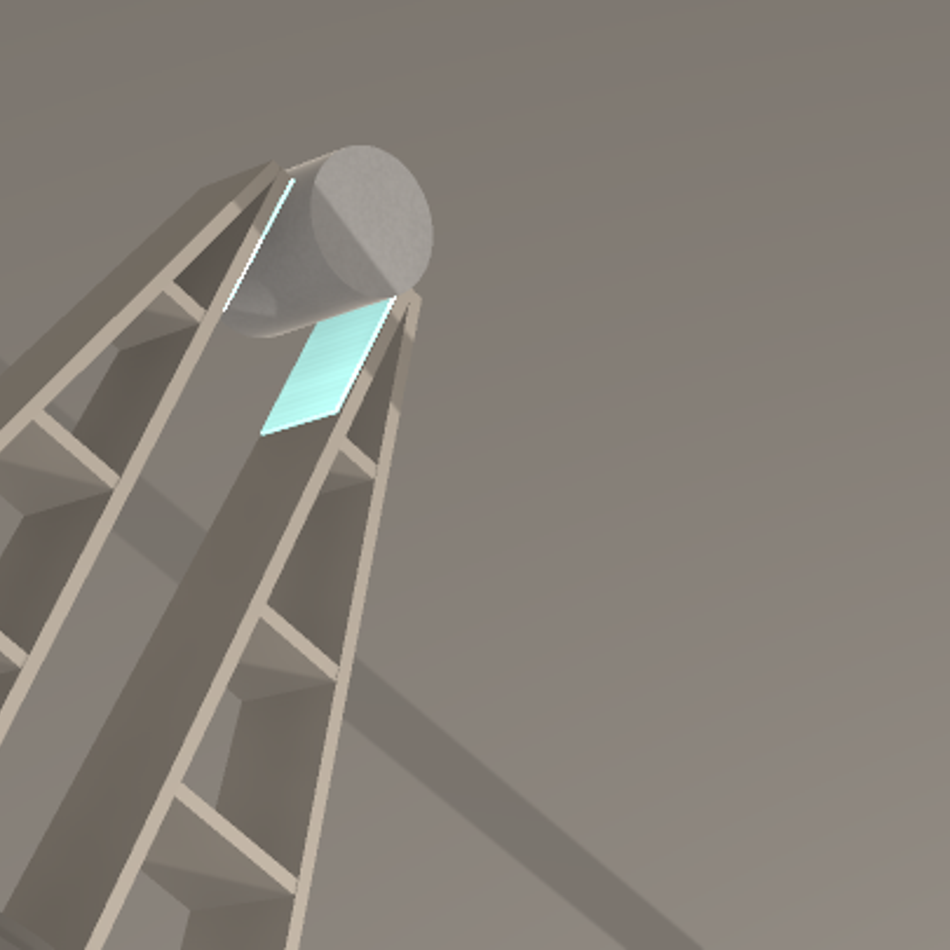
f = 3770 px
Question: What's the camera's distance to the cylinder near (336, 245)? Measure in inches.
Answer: 19.5 inches.

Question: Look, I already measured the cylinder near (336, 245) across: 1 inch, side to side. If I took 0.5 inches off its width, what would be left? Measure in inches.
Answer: 0.5 inches.

